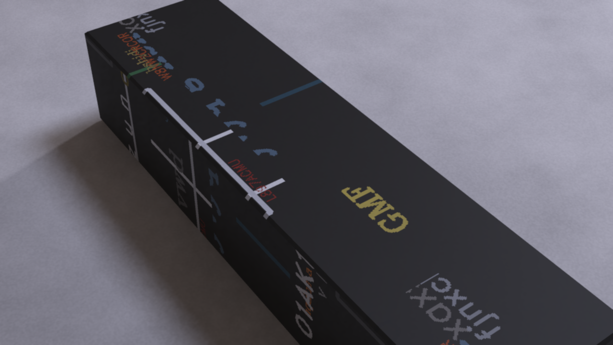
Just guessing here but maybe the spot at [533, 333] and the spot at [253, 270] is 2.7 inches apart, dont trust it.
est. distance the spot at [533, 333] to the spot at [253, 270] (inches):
3
